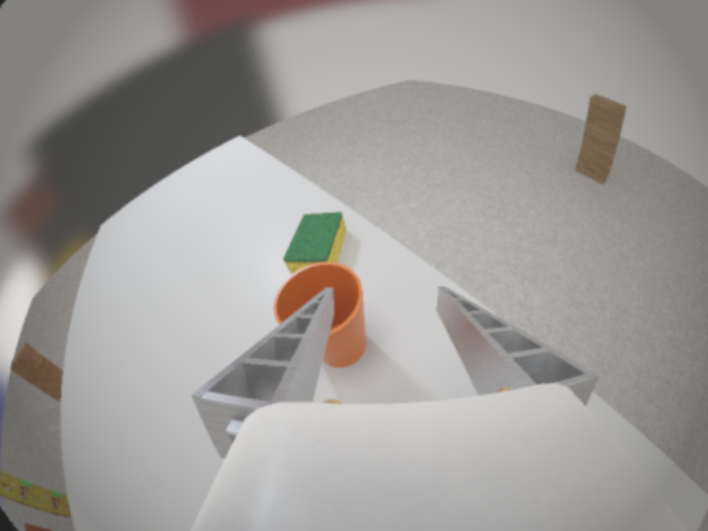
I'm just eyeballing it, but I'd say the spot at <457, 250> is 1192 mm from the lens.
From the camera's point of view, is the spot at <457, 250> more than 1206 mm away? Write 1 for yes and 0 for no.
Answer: 1
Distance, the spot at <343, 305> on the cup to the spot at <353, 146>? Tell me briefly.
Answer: Looks like 2727 mm.
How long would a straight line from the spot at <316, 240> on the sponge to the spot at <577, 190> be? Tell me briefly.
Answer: 2288 mm
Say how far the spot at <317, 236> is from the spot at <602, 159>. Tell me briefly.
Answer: Around 2530 mm, point to point.
